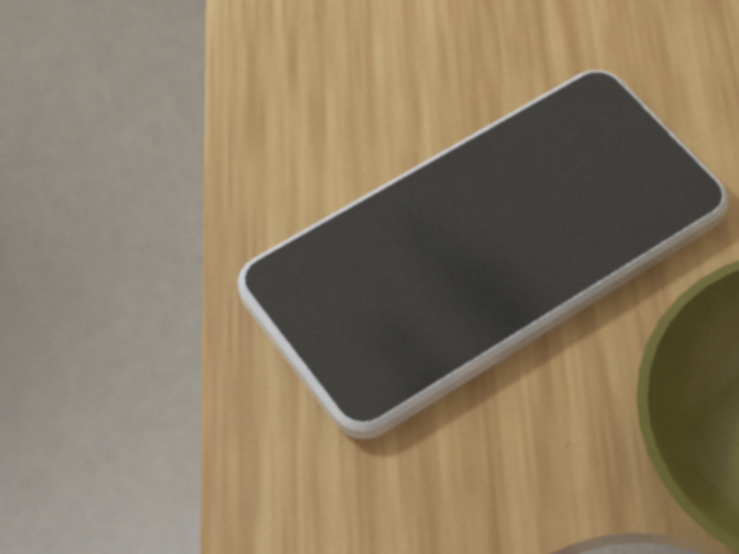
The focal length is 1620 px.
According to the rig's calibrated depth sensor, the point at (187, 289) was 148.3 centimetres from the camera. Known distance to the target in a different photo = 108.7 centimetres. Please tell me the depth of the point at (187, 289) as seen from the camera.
148.3 centimetres
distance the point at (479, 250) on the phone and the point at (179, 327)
roughly 101.1 centimetres
